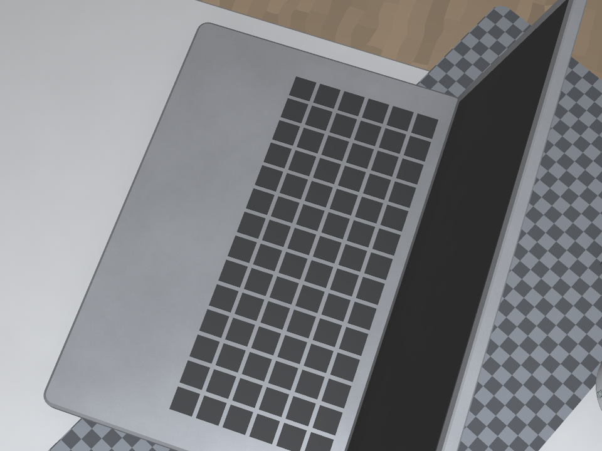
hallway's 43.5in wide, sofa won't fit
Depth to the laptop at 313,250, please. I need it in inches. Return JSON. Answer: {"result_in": 29.5}
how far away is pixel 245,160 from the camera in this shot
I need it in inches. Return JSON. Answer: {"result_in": 30.4}
